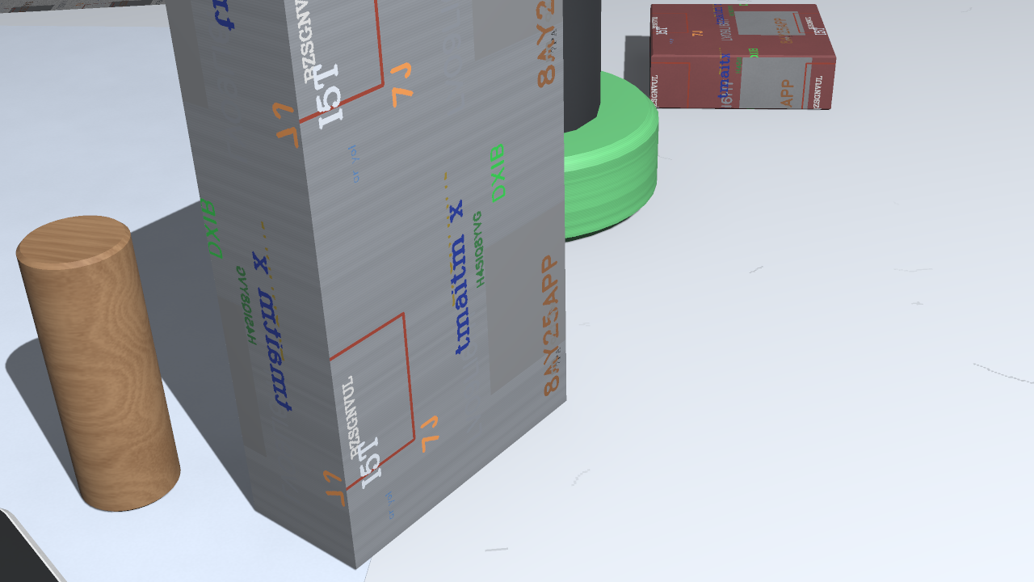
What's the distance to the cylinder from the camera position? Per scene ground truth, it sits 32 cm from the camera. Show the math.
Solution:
Depth ≈ 32.0 cm (your figure)
There's nothing to calculate: the depth is 32.0 cm.
